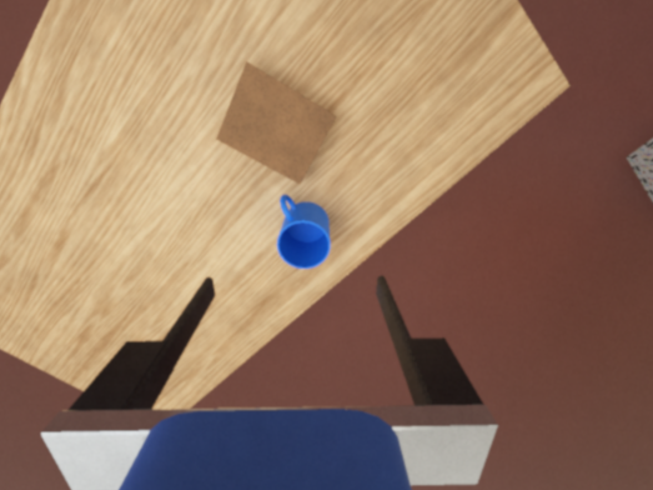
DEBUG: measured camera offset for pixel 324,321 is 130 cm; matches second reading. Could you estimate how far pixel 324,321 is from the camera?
130 cm.

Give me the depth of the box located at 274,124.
32.4 cm.

